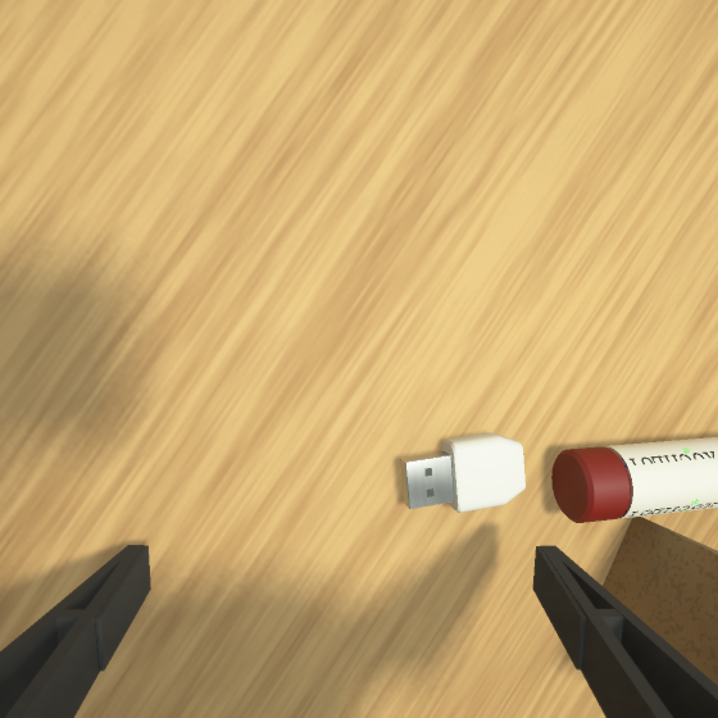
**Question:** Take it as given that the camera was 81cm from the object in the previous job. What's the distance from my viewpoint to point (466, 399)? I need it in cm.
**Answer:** 15.4

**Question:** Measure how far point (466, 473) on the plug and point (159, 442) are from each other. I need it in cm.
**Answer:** 7.3

